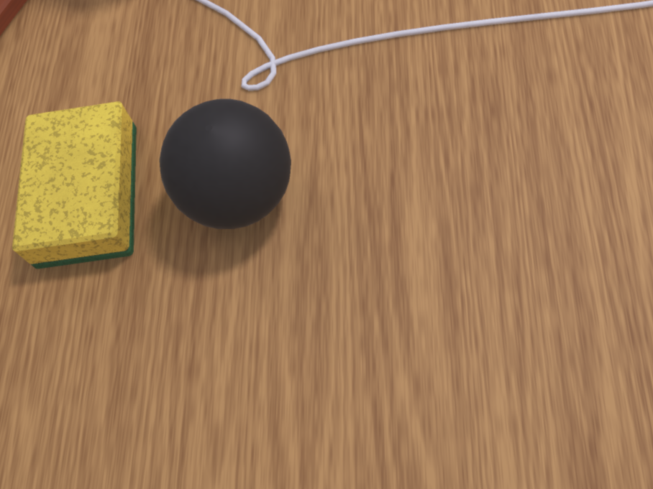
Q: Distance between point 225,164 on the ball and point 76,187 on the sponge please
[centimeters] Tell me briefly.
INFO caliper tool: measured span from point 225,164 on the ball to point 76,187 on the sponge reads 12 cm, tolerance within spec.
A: 12 cm, going by the figure you gave.
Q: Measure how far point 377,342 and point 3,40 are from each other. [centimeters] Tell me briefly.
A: 39.2 cm
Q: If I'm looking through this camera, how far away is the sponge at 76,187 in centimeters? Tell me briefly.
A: Depth: 48.3 cm.
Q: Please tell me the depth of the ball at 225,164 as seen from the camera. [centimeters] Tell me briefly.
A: 42.5 cm.
